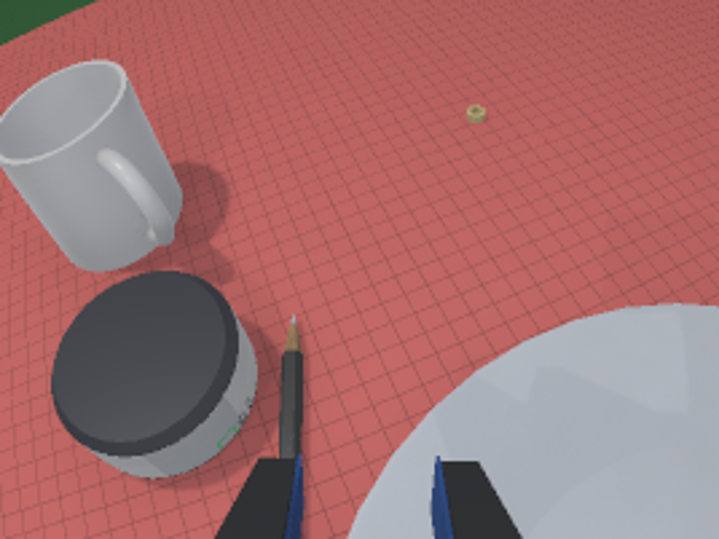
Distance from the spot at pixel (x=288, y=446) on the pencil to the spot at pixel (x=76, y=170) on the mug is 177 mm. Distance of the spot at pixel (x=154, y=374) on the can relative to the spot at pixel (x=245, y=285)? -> 88 mm
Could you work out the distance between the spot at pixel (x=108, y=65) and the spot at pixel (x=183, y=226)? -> 109 mm
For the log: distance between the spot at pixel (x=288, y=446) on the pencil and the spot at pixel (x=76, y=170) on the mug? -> 177 mm
